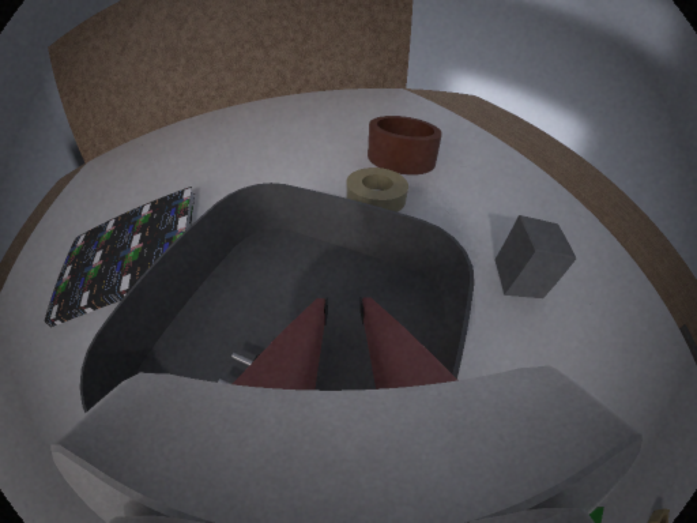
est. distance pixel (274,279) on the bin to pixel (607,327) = 31.6 centimeters
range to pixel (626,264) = 20.8 centimeters
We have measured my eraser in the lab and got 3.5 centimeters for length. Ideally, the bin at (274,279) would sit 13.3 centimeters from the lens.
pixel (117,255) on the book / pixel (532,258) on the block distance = 37.6 centimeters
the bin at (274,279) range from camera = 19.3 centimeters
